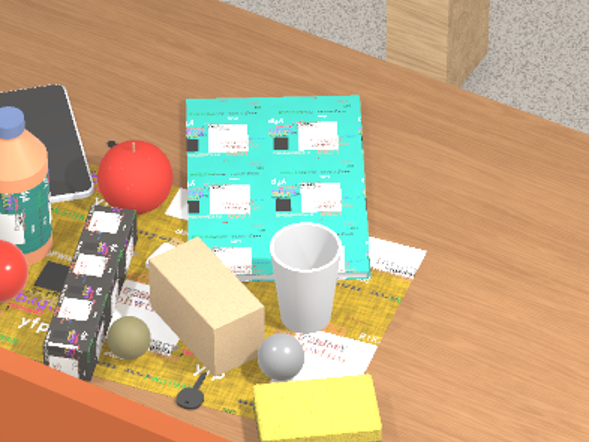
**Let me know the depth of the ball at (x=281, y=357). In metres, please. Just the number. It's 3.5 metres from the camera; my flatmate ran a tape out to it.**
3.5

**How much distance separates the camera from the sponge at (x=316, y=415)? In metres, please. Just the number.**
3.46

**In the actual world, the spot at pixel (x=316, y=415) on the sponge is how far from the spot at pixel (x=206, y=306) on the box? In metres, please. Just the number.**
0.15

